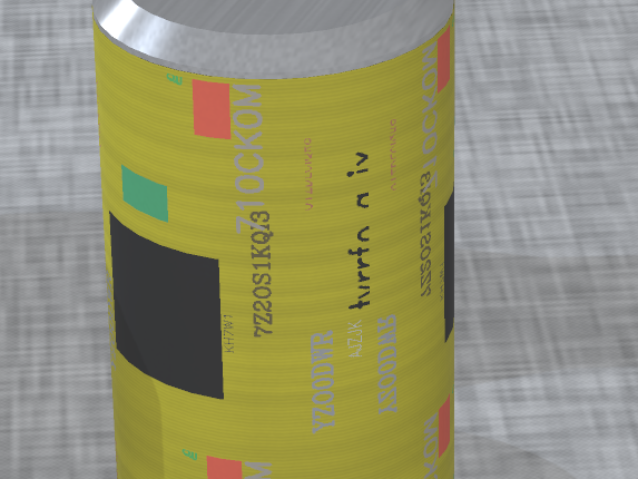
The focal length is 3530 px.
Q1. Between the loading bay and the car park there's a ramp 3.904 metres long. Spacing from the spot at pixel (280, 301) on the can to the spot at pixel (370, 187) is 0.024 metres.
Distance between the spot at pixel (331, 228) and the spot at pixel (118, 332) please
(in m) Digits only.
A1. 0.049

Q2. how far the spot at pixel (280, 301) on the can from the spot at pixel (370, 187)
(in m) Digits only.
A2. 0.024

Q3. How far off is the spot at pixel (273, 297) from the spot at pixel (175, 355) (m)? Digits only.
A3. 0.022

